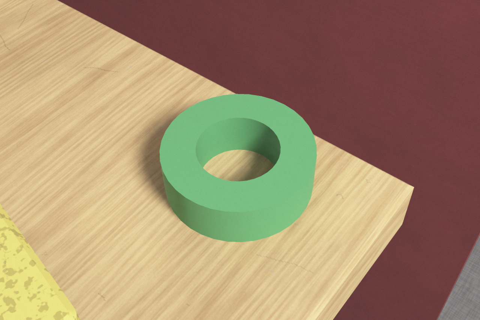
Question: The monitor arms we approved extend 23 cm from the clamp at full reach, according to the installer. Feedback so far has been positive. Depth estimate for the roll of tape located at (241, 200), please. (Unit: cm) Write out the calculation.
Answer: True span ~ 5.6 cm
Endpoints: (161, 168), (315, 168)
Apparent span = 315 - 161 = 154 px
Focal length ~ 610 px
Distance = focal length * true span / apparent span = 610 * 5.6 / 154 = 22.2 cm
